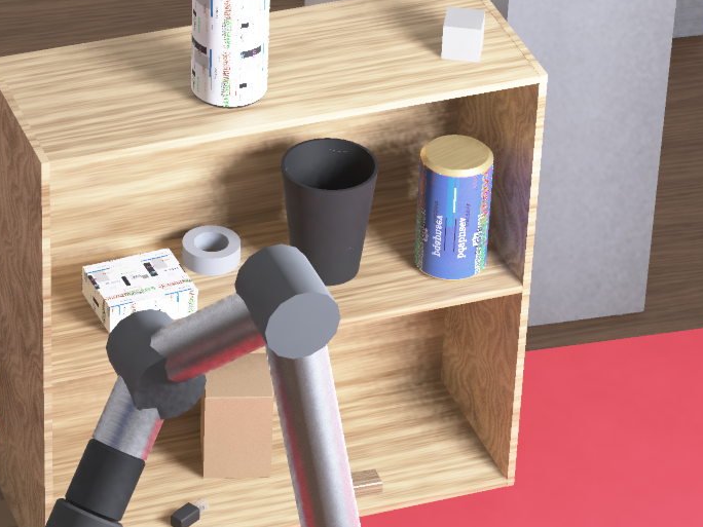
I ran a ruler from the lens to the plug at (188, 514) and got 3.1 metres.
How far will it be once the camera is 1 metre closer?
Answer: 2.1 metres
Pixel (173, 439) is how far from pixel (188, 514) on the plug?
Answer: about 0.12 metres
